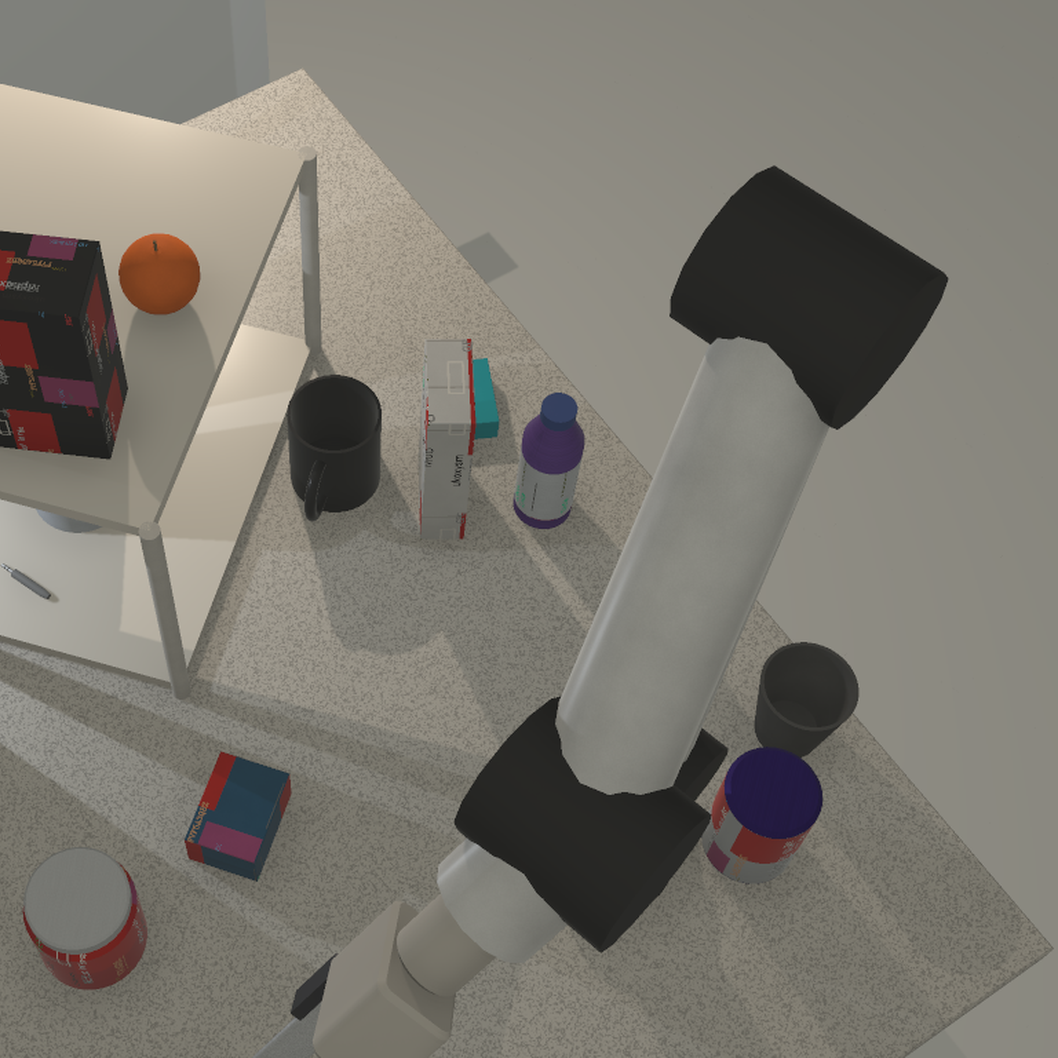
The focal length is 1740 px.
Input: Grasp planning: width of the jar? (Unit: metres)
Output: 0.08
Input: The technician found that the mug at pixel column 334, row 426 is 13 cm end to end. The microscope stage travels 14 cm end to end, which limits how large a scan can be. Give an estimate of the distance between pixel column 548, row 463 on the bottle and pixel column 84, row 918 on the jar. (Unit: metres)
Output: 0.57
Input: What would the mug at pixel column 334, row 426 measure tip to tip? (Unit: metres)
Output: 0.13
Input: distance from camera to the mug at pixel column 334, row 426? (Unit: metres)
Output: 1.7
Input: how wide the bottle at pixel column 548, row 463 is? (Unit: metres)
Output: 0.05
